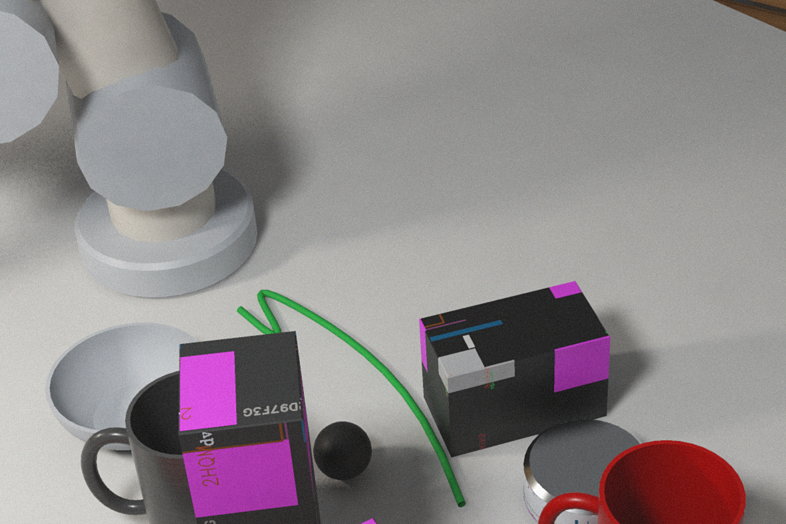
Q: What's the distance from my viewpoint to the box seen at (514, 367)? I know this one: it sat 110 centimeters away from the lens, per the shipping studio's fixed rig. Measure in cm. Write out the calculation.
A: Depth = 110.0 cm (as stated)
No estimate is needed, so the answer is 110.0 cm.
